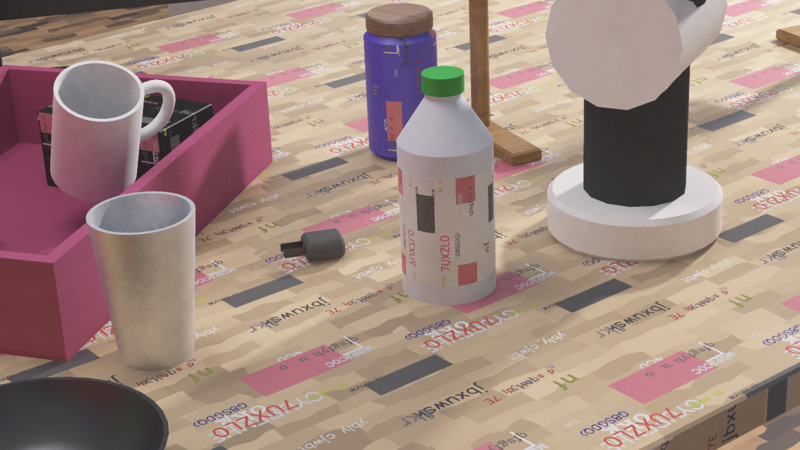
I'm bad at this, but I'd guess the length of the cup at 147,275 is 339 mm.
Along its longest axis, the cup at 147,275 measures 121 mm.
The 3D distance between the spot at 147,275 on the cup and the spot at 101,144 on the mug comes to 211 mm.
